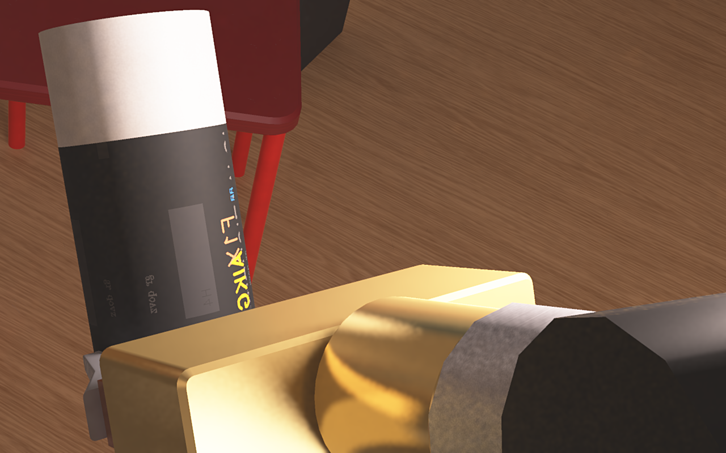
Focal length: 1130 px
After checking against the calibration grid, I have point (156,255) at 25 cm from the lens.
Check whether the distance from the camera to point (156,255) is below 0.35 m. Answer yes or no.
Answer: yes
